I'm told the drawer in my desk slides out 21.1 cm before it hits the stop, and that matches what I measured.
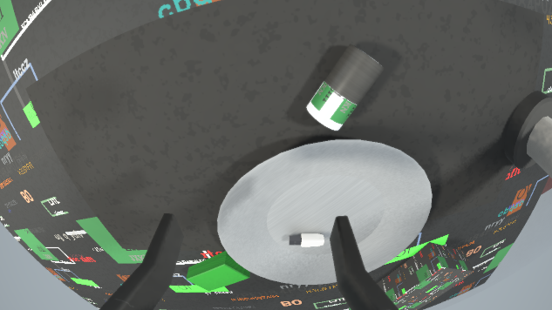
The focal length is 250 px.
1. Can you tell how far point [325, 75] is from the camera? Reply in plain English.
About 15.5 cm.
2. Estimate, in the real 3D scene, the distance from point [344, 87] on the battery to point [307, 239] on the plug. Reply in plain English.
Close to 15.4 cm.
